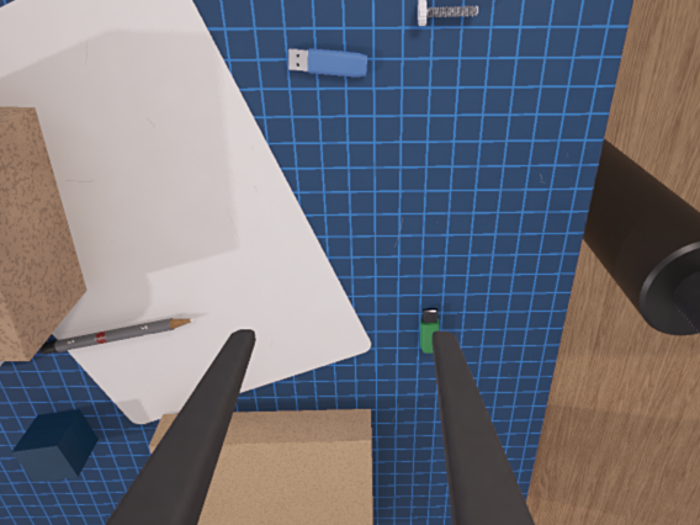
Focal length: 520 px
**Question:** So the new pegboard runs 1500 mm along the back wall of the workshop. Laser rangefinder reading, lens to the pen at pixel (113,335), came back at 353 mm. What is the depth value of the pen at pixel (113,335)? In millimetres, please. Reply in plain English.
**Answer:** The distance from the camera to the pen at pixel (113,335) is 353 mm.

